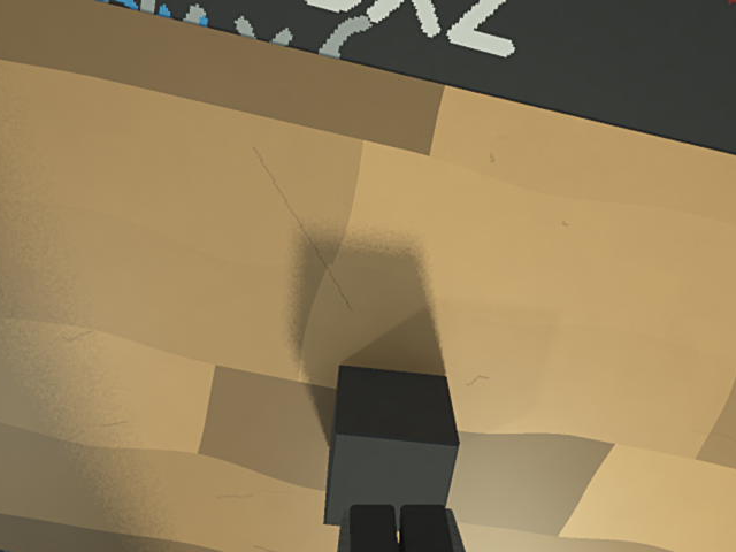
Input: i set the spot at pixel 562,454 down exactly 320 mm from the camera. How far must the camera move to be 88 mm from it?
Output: 232 mm.
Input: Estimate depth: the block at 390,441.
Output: 256 mm.
